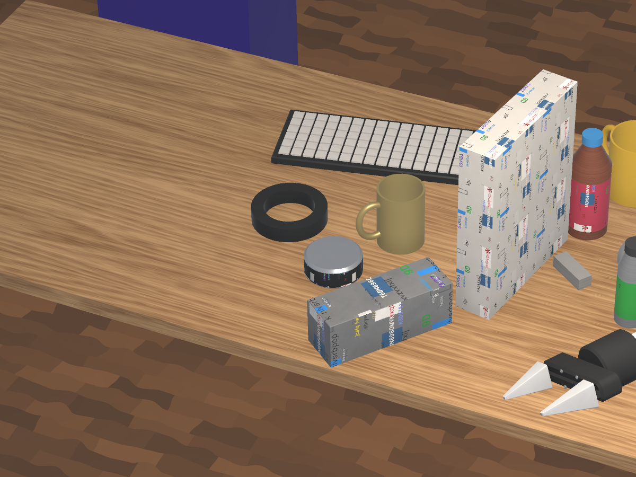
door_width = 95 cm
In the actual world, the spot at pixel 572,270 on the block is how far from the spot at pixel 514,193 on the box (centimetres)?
20

